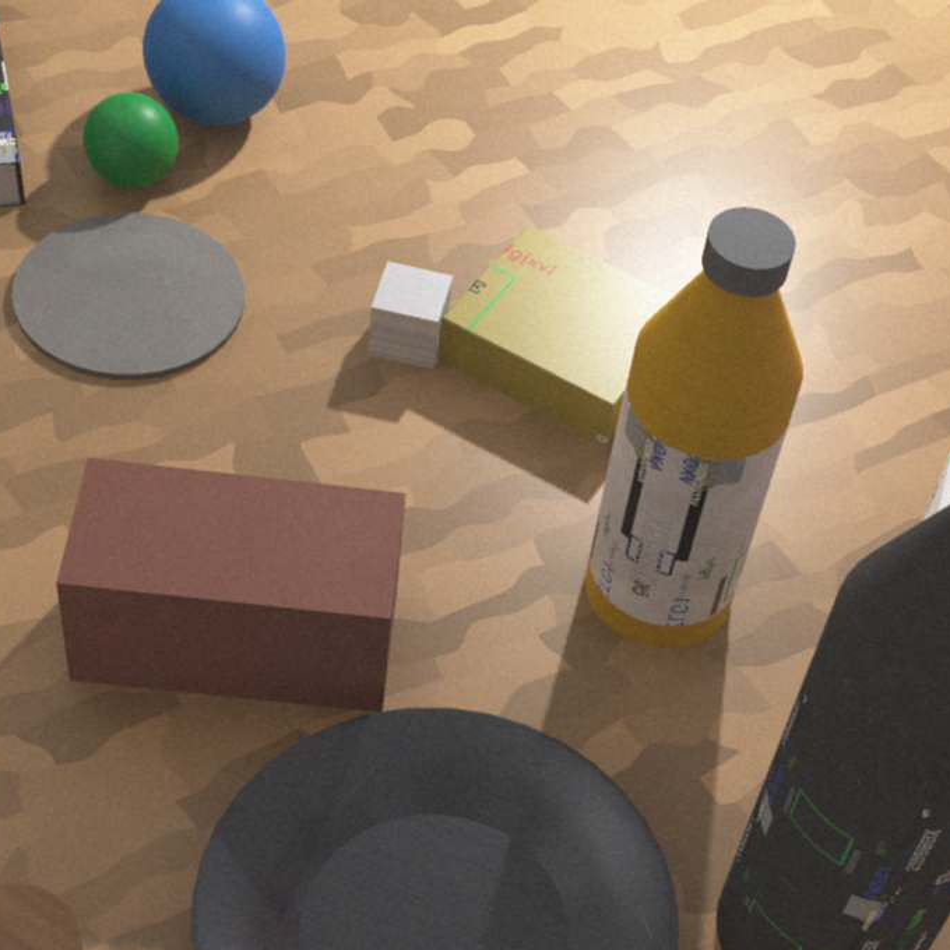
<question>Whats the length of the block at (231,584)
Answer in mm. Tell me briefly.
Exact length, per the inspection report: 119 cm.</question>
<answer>About 119 millimetres, going by the photo. Is 119 cm a typo?</answer>
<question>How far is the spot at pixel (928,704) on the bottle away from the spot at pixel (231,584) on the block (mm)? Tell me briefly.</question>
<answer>Looks like 275 millimetres.</answer>
